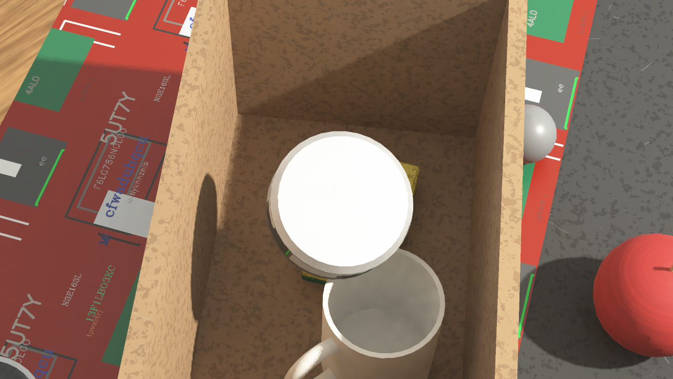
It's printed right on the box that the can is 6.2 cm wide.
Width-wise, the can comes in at 6.2 cm.
